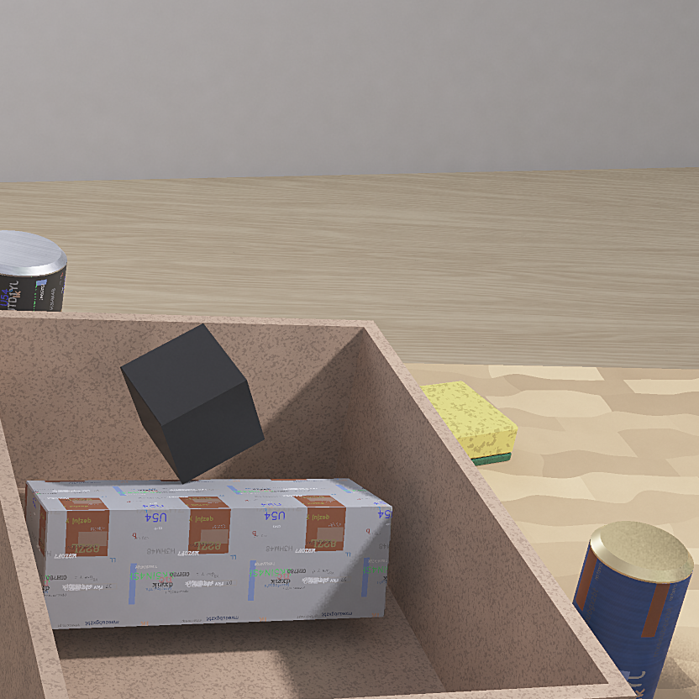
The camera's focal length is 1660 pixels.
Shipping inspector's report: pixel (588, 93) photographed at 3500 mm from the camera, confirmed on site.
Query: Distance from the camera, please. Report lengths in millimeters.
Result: 3500
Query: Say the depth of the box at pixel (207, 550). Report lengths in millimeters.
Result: 783
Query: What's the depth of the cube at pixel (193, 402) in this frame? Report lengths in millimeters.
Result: 799
